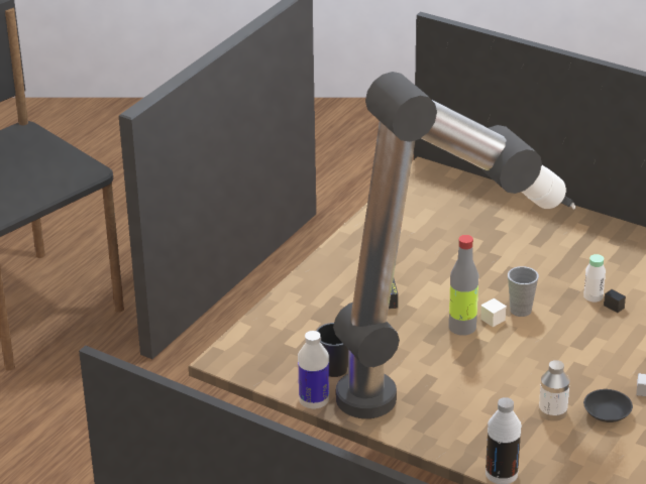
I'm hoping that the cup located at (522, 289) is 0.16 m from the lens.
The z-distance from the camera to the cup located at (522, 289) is 3.76 m.
